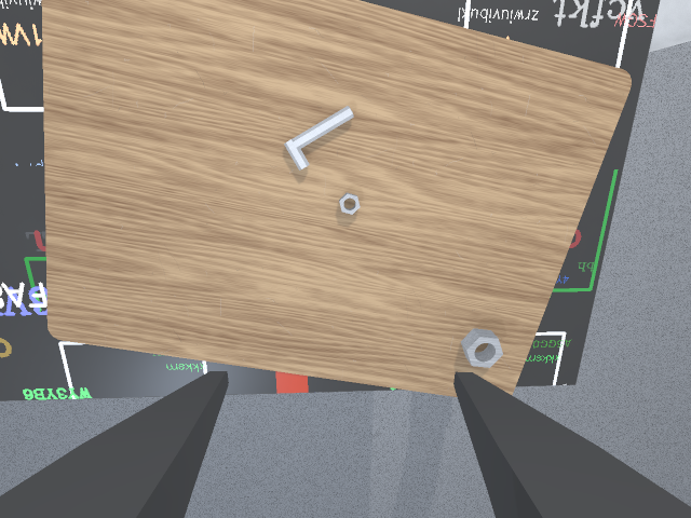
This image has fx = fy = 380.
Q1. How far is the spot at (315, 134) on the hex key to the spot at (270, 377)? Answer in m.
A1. 0.237 m

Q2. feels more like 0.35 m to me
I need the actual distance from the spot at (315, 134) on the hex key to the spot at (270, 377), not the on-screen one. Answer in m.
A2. 0.237 m

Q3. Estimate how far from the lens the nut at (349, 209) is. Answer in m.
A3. 0.329 m

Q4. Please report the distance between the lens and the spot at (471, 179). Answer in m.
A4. 0.333 m

